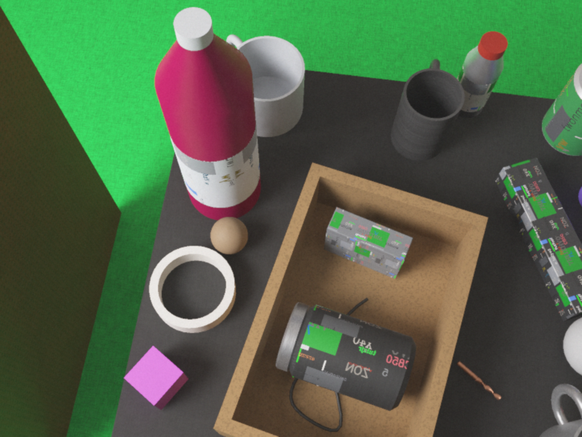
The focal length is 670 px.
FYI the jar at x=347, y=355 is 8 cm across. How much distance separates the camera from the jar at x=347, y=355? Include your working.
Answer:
Real span = 8.0 cm, as given
Edge pixels: (334, 391), (359, 319)
Apparent span = √((359 - 334)² + (391 - 319)²) = 76 px
Depth = focal length · real span / apparent span = 670 · 8.0 / 76 = 70.5 cm
